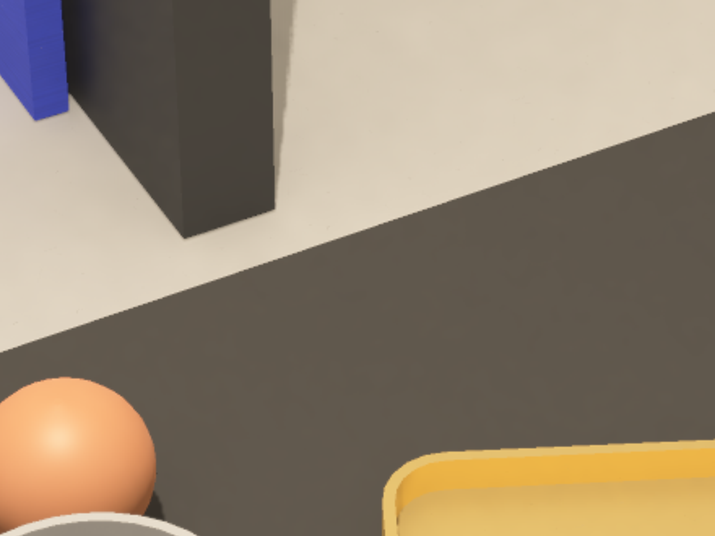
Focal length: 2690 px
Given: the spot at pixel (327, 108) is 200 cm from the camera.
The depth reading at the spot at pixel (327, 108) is 200 cm.
